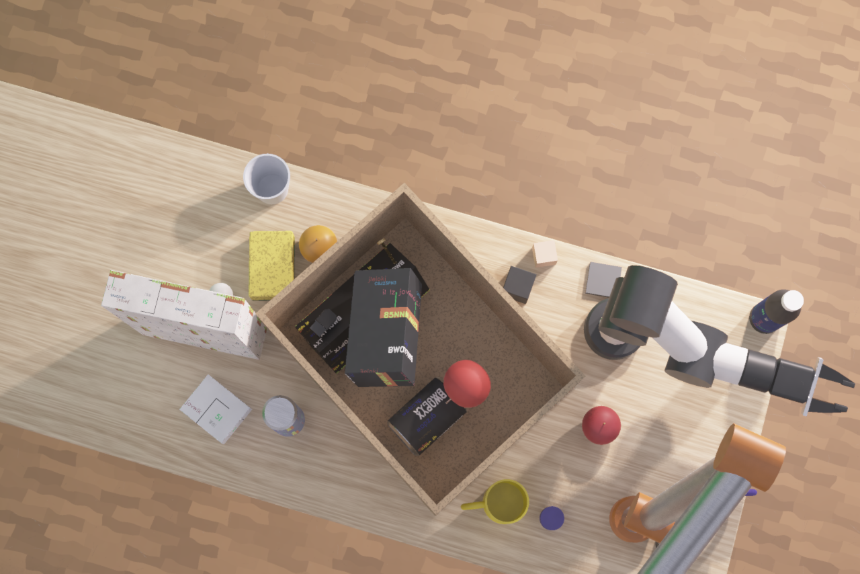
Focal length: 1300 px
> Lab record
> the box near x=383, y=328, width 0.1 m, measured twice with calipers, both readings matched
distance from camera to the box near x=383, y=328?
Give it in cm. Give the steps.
Real span ≈ 10.0 cm (as stated)
Opposite edges: (349, 325), (418, 330)
Span in pixels = √((418 − 349)² + (330 − 325)²) = 69 px
Distance = focal length × real span / span in pixels = 1300 × 10.0 / 69 = 188.4 cm
